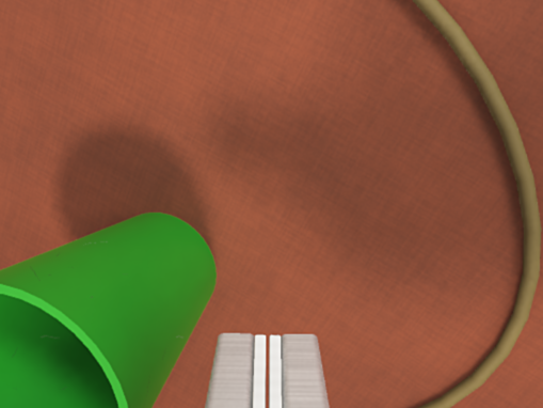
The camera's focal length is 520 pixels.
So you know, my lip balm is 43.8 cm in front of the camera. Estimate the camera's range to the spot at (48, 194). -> 24.5 cm
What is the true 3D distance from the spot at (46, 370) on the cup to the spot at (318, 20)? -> 16.6 cm
